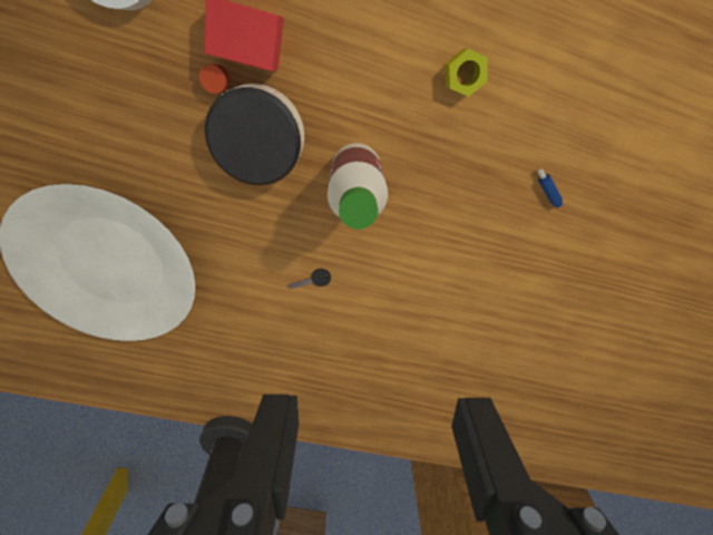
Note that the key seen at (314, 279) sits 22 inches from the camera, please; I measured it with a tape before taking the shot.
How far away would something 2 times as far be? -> 44 inches.
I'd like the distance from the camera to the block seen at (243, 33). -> 14.4 inches.
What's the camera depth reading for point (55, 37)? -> 15.7 inches.
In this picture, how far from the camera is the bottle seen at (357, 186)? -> 14.3 inches.
